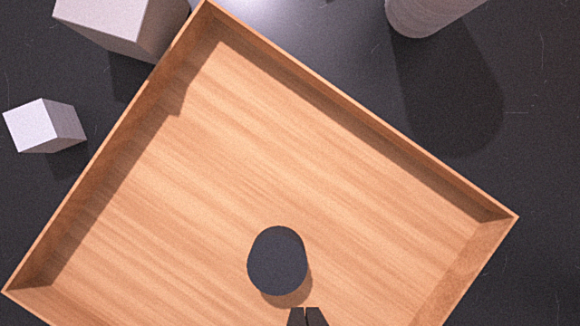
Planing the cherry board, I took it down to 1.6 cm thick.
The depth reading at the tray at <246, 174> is 21 cm.
